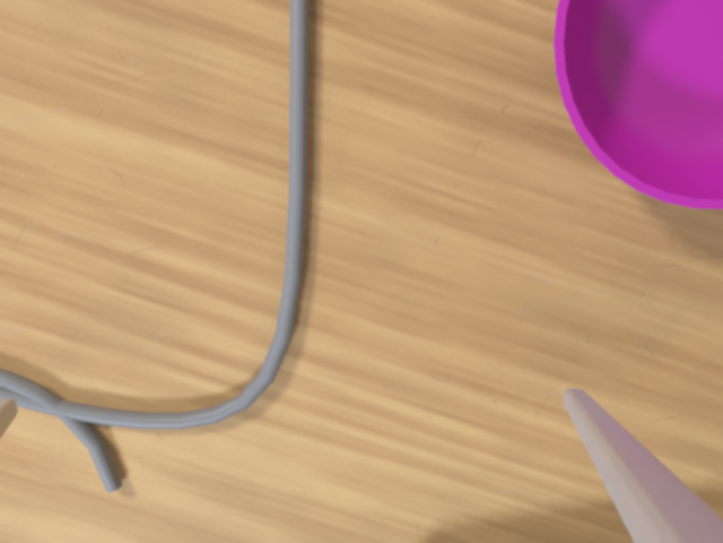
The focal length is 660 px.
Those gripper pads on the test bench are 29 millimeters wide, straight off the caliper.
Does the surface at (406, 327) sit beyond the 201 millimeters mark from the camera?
yes
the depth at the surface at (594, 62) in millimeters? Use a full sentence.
In camera coordinates, the surface at (594, 62) has a depth of 222 millimeters.
